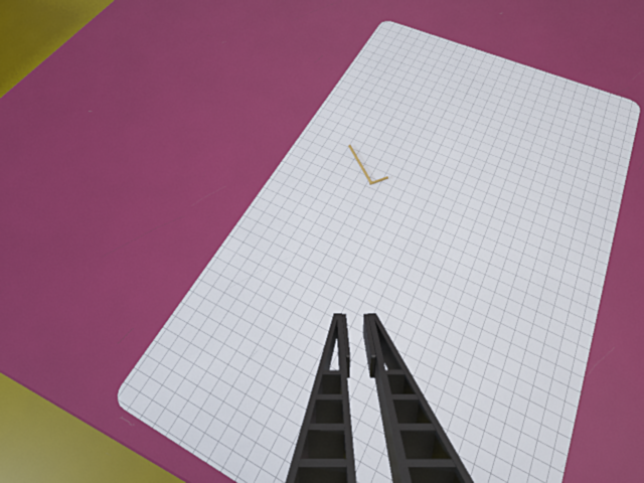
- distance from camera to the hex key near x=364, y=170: 351 mm.
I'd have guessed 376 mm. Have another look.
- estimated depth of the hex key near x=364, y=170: 351 mm.
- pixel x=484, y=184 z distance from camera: 348 mm.
